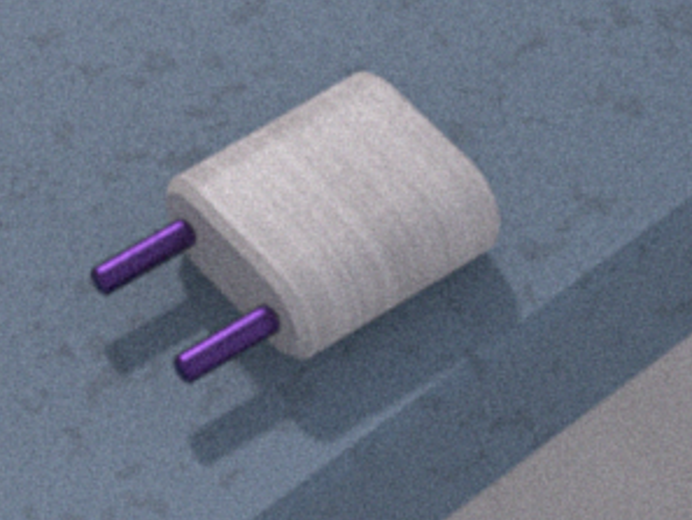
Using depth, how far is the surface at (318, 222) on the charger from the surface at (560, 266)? 1.4 in.
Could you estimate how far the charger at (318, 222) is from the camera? 23.7 in.
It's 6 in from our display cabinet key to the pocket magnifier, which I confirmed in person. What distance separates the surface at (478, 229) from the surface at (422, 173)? 0.4 in.
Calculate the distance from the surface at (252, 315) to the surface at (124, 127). 1.9 in.
